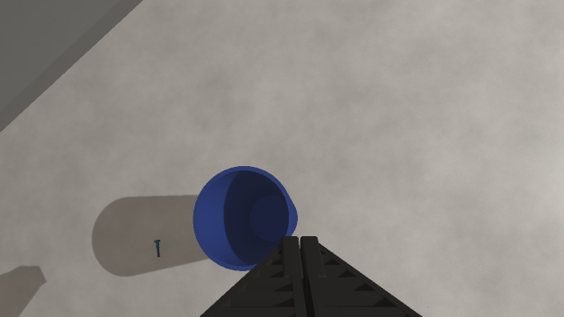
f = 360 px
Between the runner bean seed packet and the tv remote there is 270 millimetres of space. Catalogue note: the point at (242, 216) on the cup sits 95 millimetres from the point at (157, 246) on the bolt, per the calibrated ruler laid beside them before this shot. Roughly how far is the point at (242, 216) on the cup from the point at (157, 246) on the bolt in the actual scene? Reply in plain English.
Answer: Going straight from the point at (242, 216) on the cup to the point at (157, 246) on the bolt covers 95 millimetres.
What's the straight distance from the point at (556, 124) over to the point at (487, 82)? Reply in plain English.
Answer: As the crow flies, the point at (556, 124) to the point at (487, 82) is 66 millimetres.
